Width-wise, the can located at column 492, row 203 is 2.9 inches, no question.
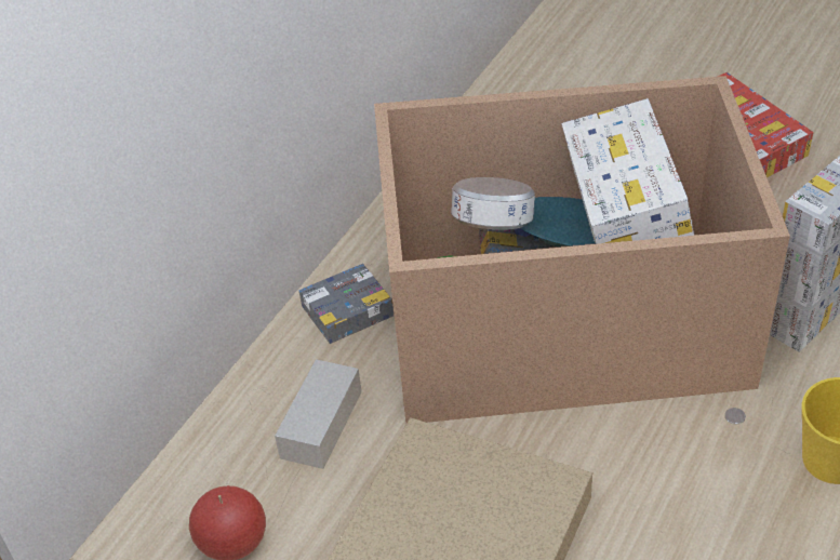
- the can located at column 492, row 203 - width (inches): 2.9
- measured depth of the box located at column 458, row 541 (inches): 41.7
